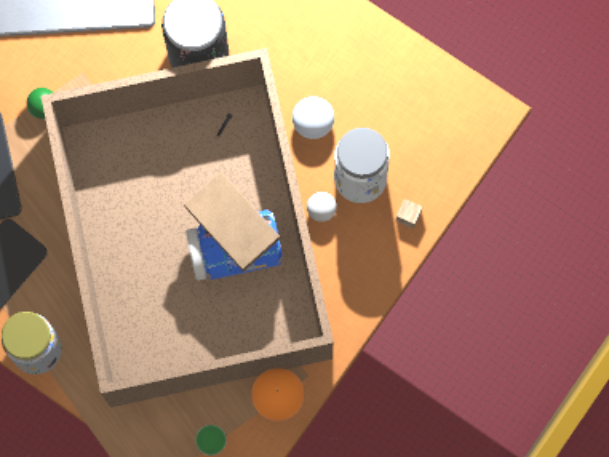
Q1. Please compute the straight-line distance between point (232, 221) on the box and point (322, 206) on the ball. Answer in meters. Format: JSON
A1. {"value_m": 0.14}

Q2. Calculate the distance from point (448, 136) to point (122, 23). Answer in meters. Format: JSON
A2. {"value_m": 0.47}

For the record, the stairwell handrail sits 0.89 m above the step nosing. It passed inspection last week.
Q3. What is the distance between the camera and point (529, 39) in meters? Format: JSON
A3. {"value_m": 3.68}

